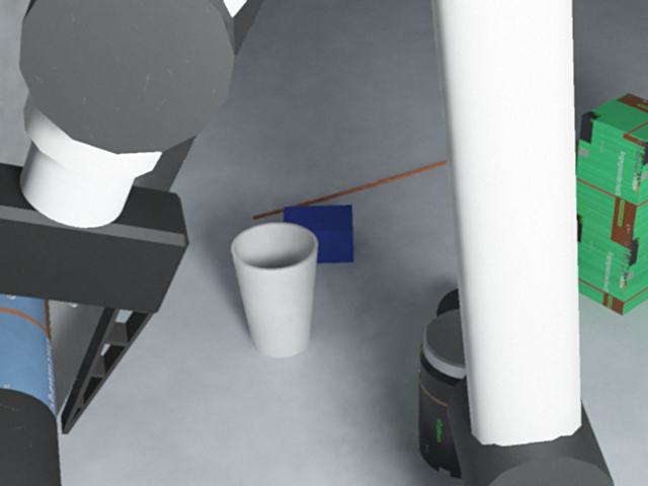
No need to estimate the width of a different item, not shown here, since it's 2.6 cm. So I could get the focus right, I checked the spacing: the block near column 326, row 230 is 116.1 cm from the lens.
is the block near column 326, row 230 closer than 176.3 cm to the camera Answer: Yes.
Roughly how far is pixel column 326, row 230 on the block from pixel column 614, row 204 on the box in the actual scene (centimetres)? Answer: 28.7
